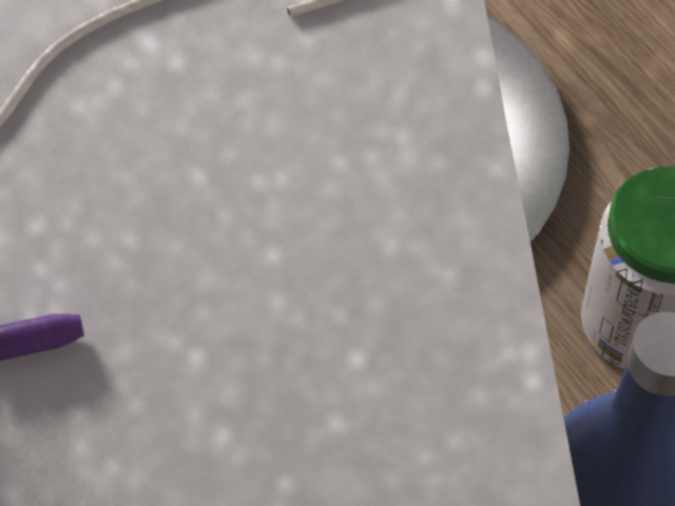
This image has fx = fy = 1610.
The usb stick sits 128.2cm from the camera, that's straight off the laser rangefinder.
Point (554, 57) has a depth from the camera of 112.7cm.
